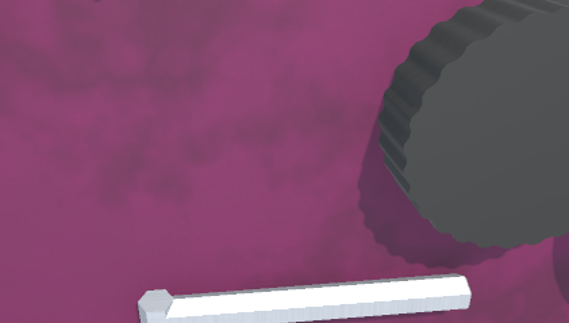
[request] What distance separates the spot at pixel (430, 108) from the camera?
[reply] around 113 millimetres
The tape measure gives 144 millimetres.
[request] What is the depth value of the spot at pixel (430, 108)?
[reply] 144 millimetres
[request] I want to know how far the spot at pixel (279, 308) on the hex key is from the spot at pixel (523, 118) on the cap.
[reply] around 89 millimetres
